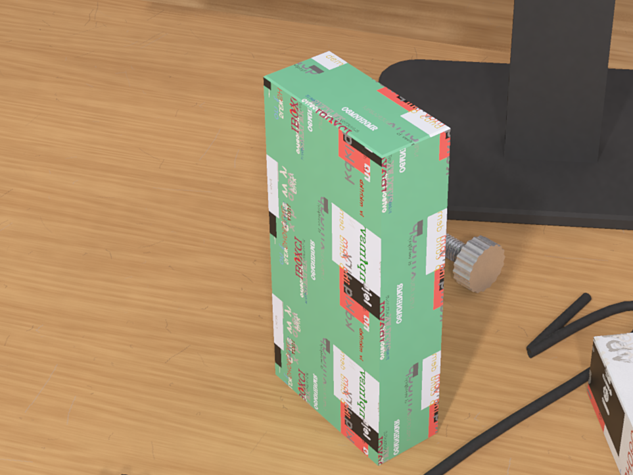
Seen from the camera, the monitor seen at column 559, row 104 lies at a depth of 88.4 cm.
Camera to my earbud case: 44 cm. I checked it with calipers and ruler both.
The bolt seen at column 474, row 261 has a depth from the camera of 80.5 cm.
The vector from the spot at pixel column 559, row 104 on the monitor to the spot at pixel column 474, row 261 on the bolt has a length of 13.2 cm.
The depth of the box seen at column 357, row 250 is 65.8 cm.
